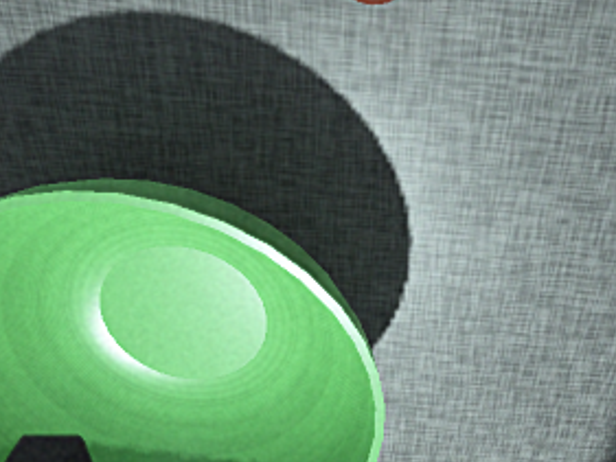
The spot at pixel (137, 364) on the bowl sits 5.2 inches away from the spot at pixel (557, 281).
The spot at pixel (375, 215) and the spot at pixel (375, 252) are 0.5 inches apart.
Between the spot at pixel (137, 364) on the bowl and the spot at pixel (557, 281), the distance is 5.2 inches.
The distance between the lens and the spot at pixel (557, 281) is 7.9 inches.
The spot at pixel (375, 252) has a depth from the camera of 8 inches.
